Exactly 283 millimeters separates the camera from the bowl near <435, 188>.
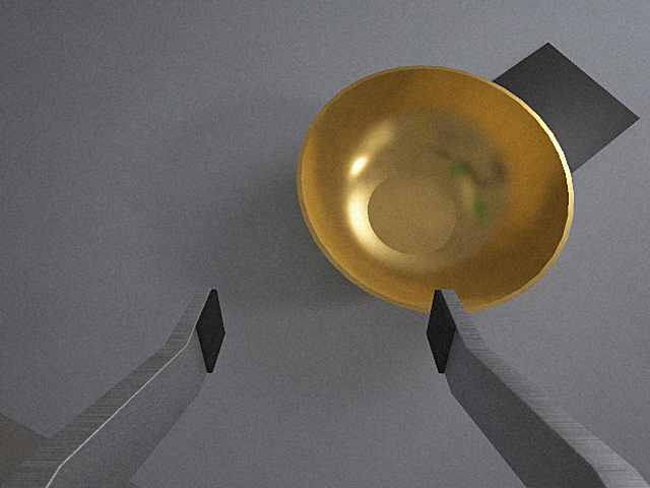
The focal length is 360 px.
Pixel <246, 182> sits 288 millimeters from the camera.
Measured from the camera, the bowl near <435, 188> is 283 millimeters away.
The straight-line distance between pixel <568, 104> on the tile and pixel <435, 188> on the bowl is 147 millimeters.
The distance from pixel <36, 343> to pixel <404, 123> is 308 millimeters.
